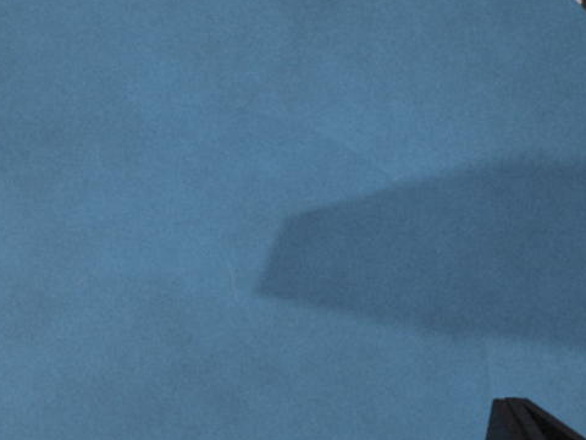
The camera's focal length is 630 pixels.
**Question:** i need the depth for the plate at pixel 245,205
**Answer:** ~162 millimetres

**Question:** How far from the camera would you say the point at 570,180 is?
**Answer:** ~158 millimetres

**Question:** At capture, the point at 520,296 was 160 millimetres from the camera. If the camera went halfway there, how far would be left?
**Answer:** 80 millimetres

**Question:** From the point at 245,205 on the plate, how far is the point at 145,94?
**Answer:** ~36 millimetres

